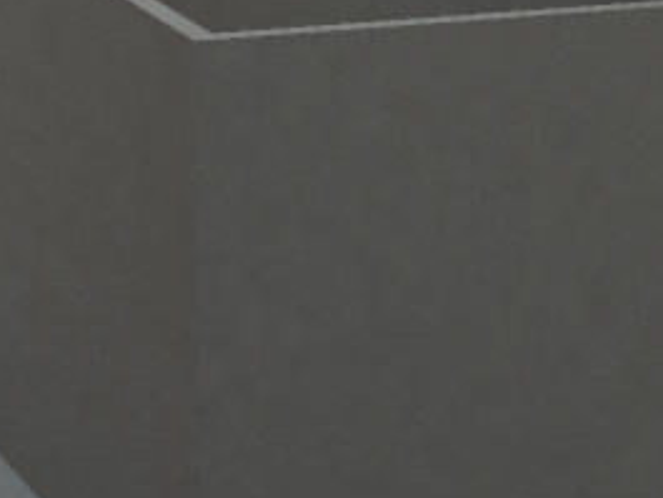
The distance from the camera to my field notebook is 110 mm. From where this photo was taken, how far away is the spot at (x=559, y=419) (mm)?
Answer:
717 mm
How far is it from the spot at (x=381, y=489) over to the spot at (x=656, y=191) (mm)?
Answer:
77 mm
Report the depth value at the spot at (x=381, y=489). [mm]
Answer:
707 mm
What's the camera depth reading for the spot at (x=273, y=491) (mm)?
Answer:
700 mm
